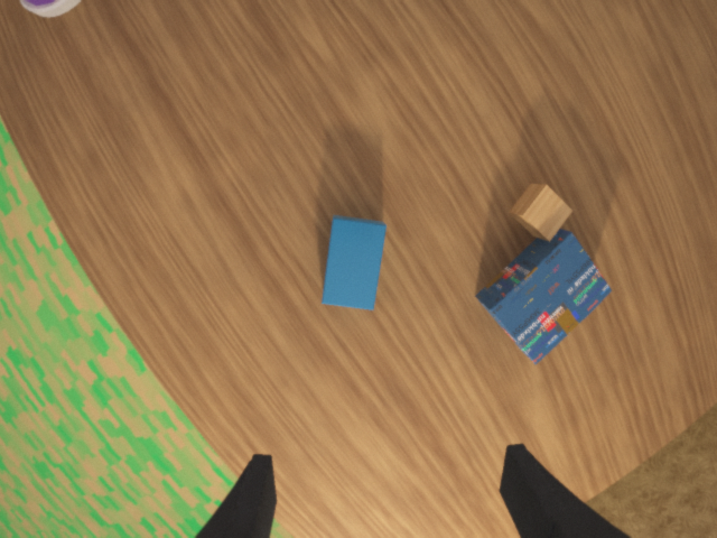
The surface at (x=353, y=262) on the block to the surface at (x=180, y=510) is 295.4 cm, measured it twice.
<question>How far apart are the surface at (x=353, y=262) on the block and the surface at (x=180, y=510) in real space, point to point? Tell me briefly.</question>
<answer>295.4 cm</answer>
